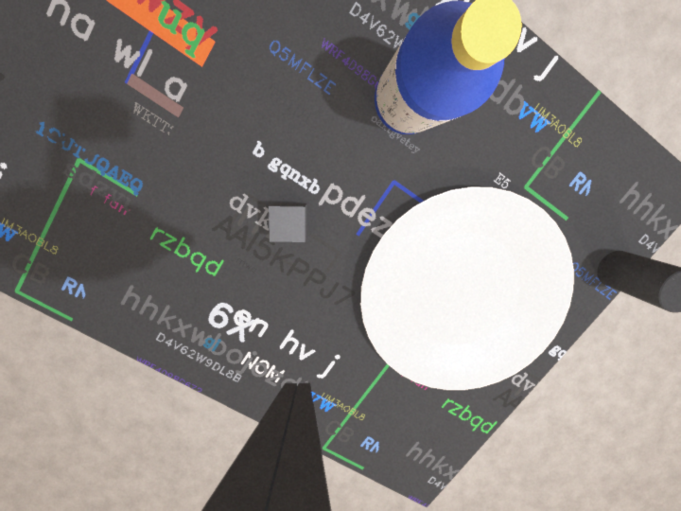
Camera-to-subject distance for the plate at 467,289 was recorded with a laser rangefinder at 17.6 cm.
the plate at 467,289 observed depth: 17.6 cm
